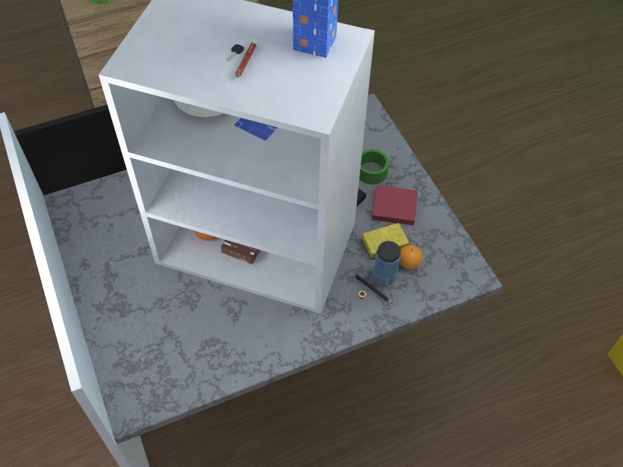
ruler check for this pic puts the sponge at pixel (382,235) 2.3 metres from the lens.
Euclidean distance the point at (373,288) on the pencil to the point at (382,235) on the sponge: 0.2 metres
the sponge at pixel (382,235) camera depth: 2.3 metres
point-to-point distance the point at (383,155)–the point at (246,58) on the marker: 0.9 metres
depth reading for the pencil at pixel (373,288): 2.2 metres
